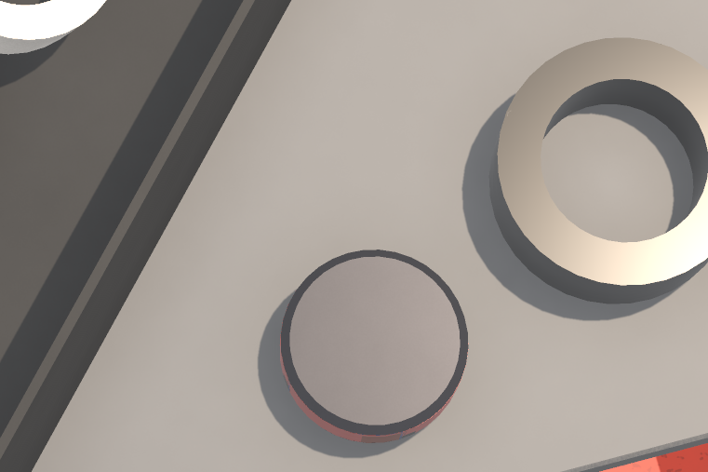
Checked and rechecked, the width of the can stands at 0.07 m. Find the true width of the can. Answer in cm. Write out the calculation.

Physical size ~ 7.0 cm, as given
No estimate is needed, so the answer is 7.0 cm.
